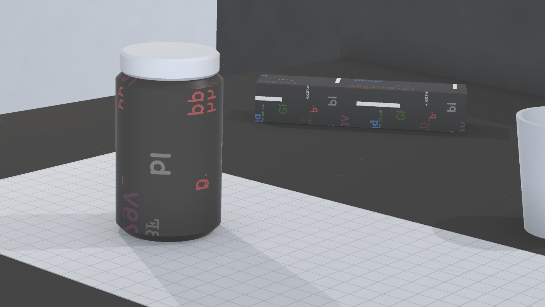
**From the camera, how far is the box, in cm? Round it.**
130

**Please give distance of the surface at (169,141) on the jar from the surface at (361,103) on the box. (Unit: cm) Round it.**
40

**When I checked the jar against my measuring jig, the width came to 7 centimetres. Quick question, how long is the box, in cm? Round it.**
19

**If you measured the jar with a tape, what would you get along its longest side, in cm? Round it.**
13

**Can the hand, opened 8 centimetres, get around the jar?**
Yep.

